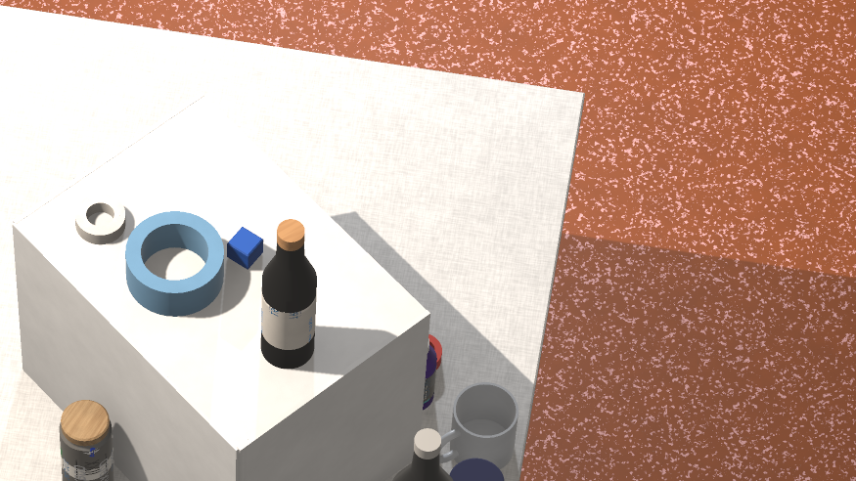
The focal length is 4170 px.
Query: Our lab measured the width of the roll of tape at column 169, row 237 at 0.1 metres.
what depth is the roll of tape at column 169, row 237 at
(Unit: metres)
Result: The depth of the roll of tape at column 169, row 237 is 4.3 metres.
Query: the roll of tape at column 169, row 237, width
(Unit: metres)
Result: For the roll of tape at column 169, row 237, the width is 0.1 metres.
